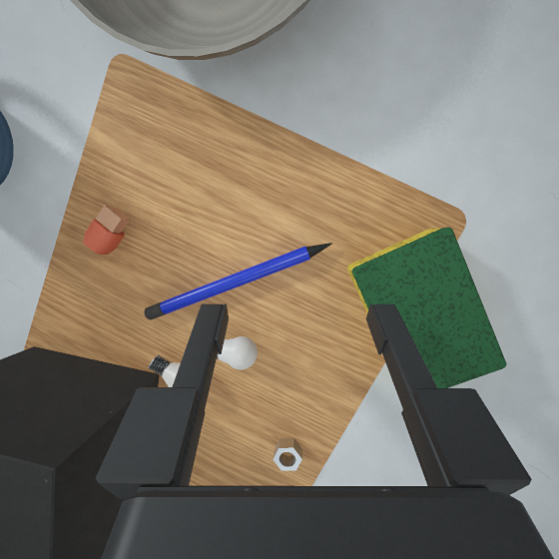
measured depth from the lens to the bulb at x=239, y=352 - 17.5 cm
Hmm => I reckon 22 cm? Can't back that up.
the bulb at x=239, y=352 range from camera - 17.5 cm
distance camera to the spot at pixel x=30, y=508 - 12.5 cm
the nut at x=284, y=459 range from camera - 20.3 cm
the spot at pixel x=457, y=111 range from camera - 16.1 cm
